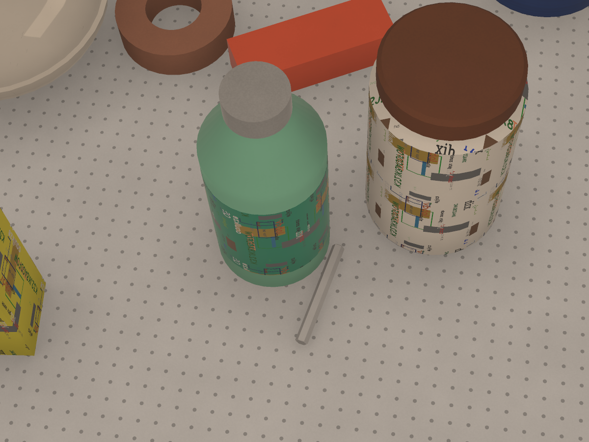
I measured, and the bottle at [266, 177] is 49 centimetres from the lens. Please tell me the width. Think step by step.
Depth ≈ 49.0 cm (your figure)
Edge pixels: (202, 176), (328, 171)
Apparent size = √((328 − 202)² + (176 − 171)²) = 126 px
Focal length ≈ 1100 px
Real size = depth × apparent size / focal length = 49.0 × 126 / 1100 = 5.6 cm
